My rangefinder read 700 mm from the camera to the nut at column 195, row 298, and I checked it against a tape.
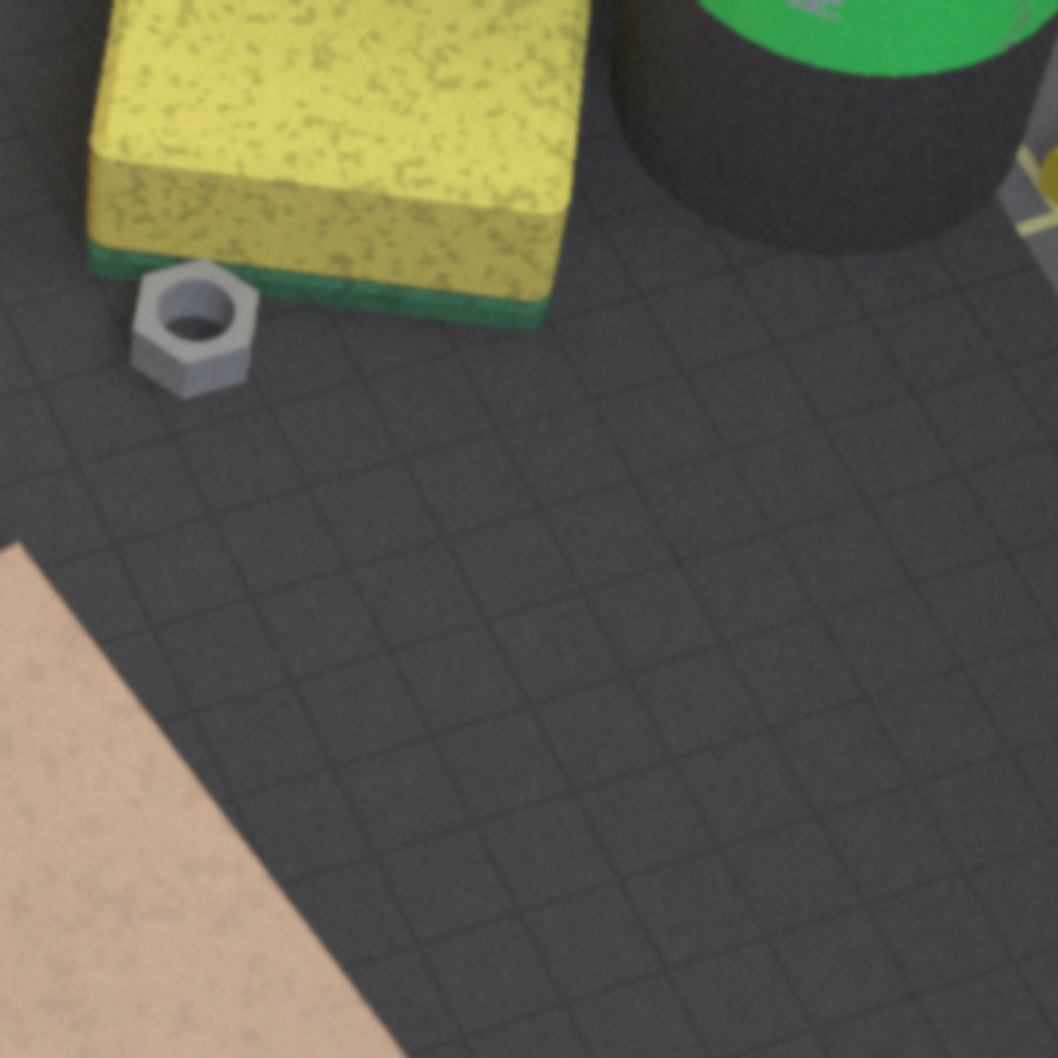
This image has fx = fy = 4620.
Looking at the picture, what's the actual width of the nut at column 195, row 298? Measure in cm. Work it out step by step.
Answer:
Depth = 70.0 cm (your figure)
Opposite edges: (136, 318), (252, 338)
Size in pixels = √((252 − 136)² + (338 − 318)²) = 118 px
Actual size = depth × size in pixels ÷ focal length = 70.0 × 118 ÷ 4620 = 1.8 cm
